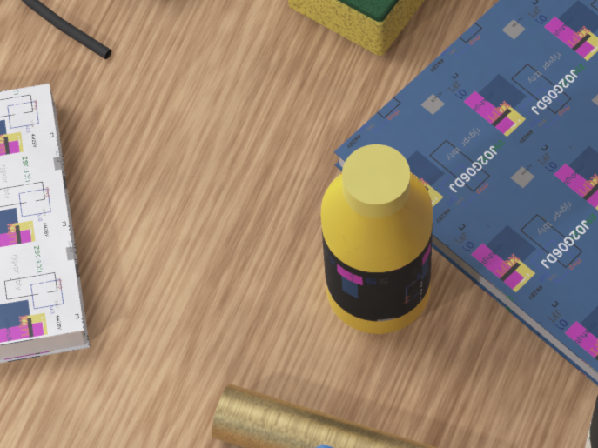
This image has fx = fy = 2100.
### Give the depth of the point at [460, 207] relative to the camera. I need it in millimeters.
1029 mm

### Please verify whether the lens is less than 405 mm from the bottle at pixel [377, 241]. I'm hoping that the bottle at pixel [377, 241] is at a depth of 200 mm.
no

